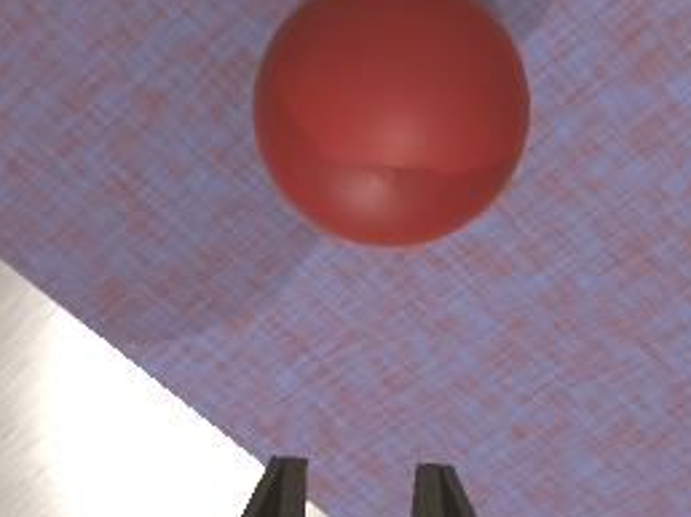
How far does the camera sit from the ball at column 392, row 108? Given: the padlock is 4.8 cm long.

18.6 cm.

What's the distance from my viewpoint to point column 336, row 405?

29.6 cm.

